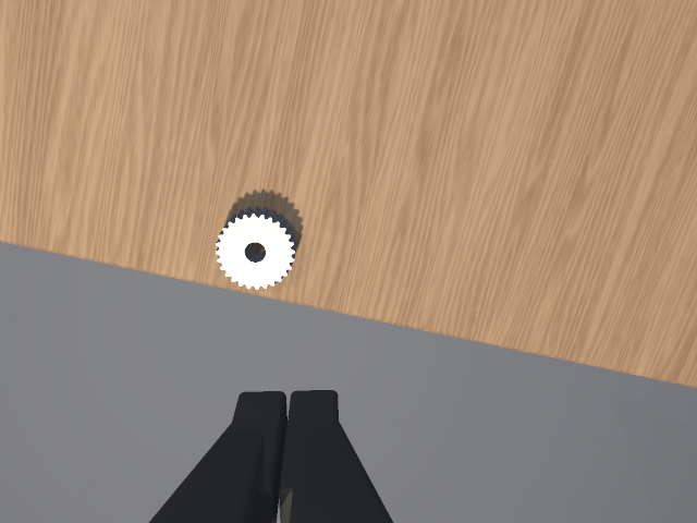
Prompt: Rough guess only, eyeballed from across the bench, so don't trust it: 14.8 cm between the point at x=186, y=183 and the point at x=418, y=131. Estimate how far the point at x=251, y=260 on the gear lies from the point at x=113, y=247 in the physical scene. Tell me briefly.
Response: About 7.9 cm, straight-line.

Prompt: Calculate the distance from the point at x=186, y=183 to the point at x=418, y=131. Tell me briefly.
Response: Straight line: 12.7 cm.

